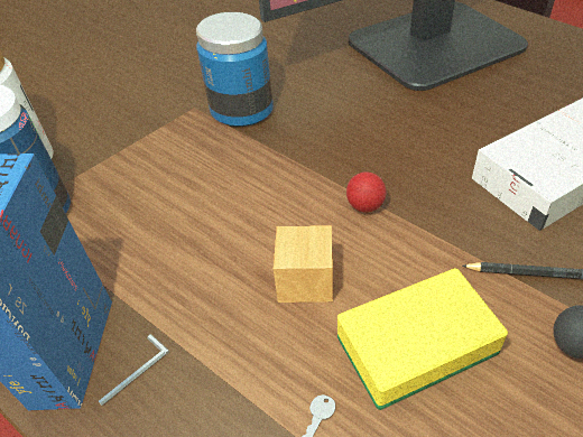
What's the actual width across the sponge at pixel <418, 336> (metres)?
0.078
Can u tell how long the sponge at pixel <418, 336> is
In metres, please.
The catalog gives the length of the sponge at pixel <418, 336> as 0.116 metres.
0.116
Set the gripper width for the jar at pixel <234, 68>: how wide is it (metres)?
0.072
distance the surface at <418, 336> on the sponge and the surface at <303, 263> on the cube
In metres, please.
0.109
